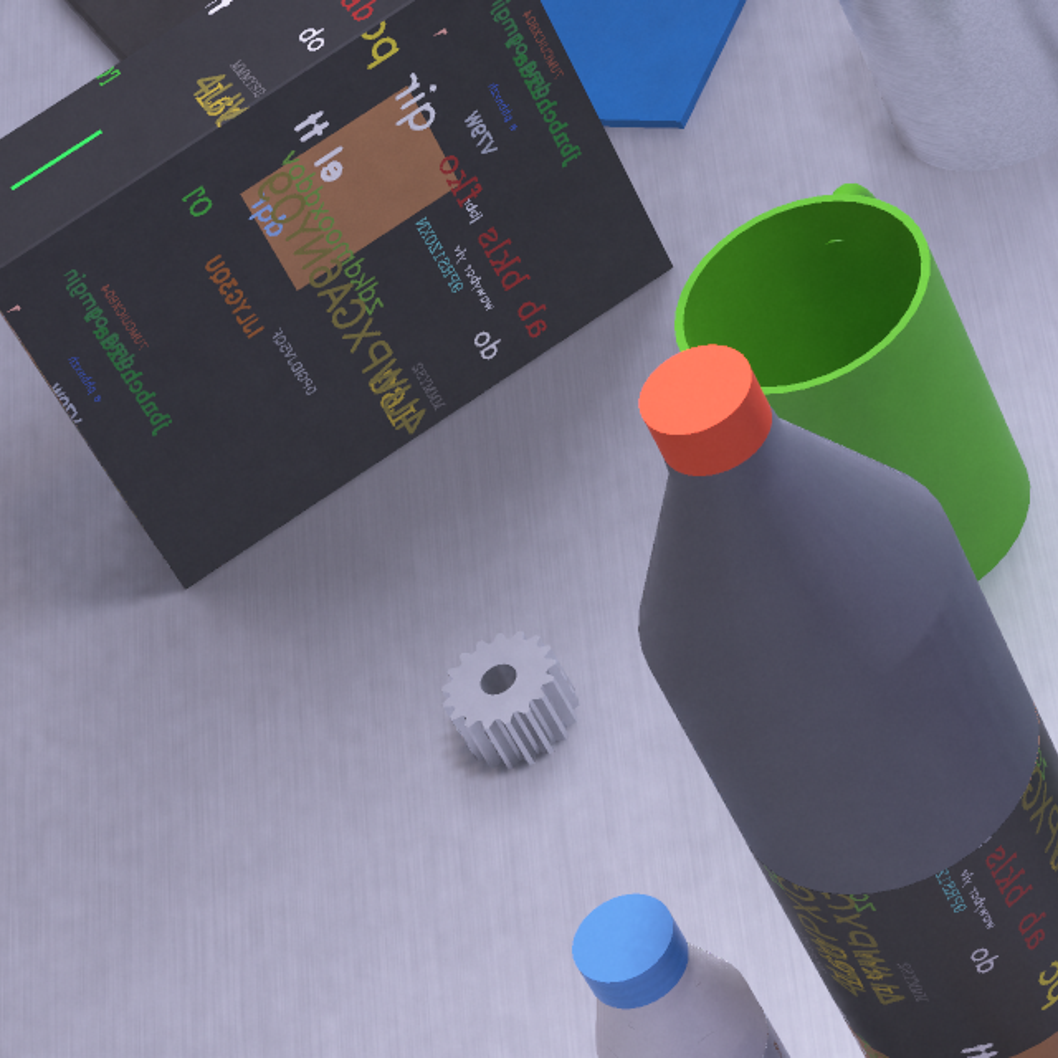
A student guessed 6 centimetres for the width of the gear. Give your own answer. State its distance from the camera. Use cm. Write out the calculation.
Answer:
True size ≈ 4.1 cm
Edge pixels: (458, 731), (563, 668)
Apparent size = √((563 − 458)² + (731 − 668)²) = 122 px
Focal length ≈ 4510 px
Distance from the camera = focal length × true size ÷ apparent size = 4510 × 4.1 ÷ 122 = 151.6 cm
